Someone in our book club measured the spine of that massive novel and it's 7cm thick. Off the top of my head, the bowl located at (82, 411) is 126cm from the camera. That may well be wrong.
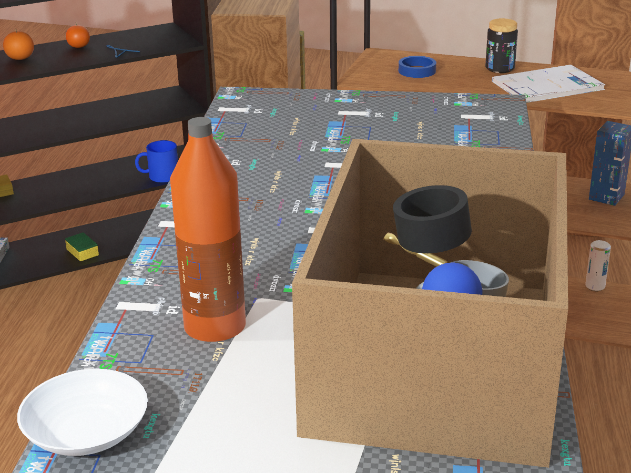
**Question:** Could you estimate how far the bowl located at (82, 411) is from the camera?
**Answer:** 131cm

